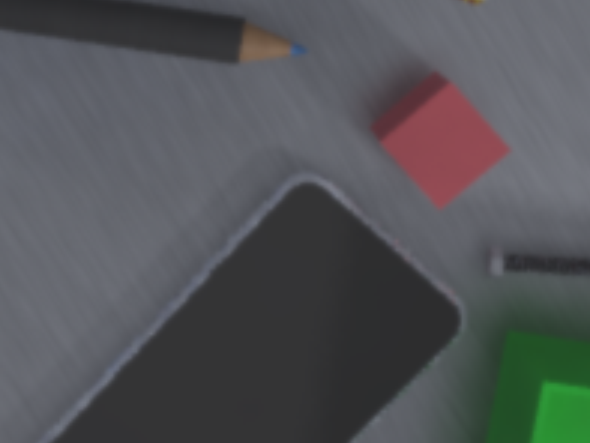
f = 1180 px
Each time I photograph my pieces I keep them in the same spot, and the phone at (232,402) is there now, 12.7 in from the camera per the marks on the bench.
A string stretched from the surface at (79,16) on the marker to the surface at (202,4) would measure 1.3 in.
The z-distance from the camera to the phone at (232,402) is 12.7 in.
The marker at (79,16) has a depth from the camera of 11.4 in.
